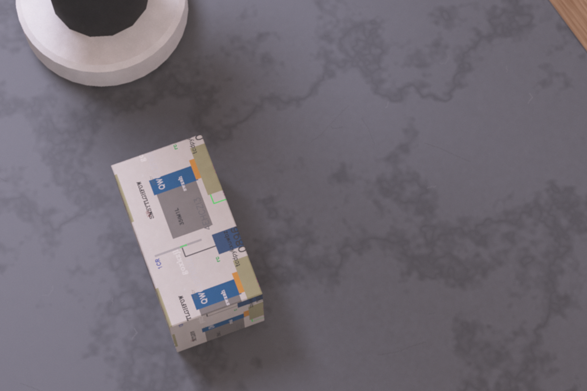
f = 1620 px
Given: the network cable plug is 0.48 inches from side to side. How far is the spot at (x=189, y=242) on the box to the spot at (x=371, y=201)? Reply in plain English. Straight line: 6 inches.
